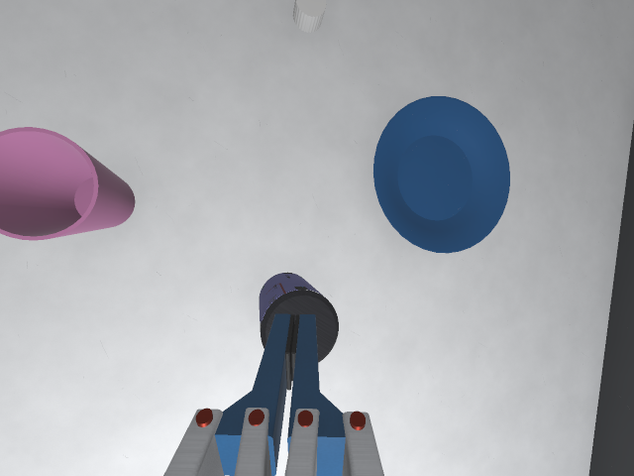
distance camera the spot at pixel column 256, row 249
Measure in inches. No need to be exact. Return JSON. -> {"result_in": 13}
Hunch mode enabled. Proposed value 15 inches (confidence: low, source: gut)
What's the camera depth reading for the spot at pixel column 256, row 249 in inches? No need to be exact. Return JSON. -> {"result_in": 13}
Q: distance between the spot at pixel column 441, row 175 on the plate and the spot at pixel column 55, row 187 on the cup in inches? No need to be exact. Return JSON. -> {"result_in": 18}
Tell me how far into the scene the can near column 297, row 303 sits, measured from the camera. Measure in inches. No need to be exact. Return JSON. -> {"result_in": 9}
